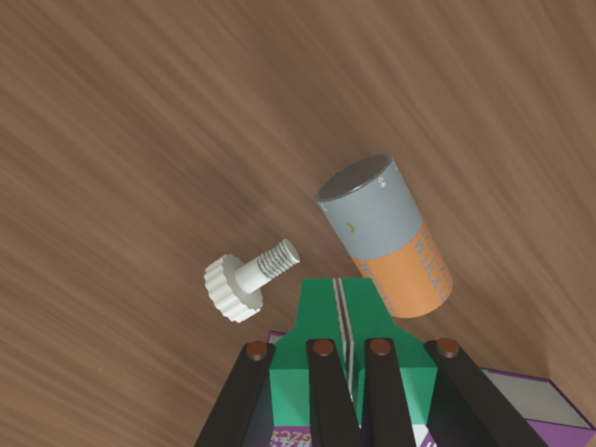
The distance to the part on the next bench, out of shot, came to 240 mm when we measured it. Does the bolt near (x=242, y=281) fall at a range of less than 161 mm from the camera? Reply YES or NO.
YES
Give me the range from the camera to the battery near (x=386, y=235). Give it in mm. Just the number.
117
